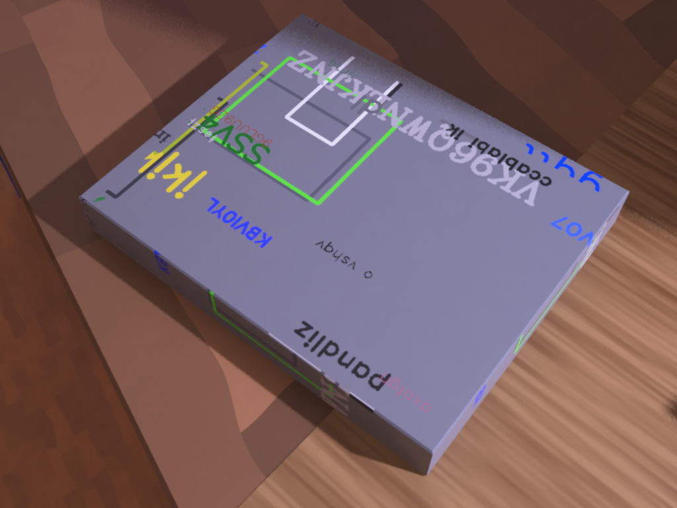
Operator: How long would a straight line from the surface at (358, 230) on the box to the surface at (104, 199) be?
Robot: about 0.108 metres
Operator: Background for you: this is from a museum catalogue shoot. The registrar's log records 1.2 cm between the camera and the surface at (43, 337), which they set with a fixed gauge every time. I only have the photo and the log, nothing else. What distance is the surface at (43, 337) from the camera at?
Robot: About 1.241 metres, going by the photo. Is 1.2 cm a typo?
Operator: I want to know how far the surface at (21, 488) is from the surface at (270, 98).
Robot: about 0.914 metres
